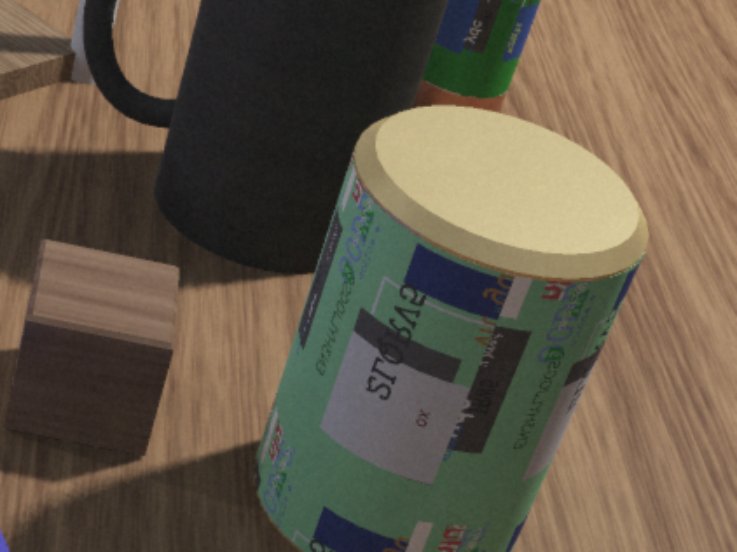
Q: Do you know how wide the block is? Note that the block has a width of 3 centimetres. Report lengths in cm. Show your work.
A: Actual size ~ 3.0 cm (given)
No estimate is needed, so the answer is 3.0 cm.
